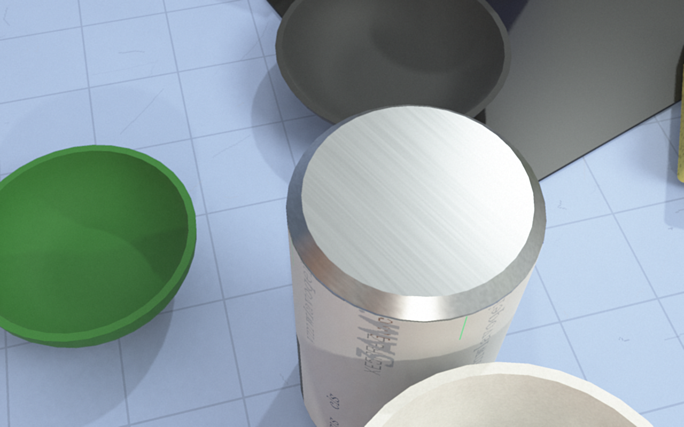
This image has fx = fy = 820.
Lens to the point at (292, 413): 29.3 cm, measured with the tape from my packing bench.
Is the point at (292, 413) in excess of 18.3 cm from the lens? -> Yep
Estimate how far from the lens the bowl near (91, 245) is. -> 32.6 cm
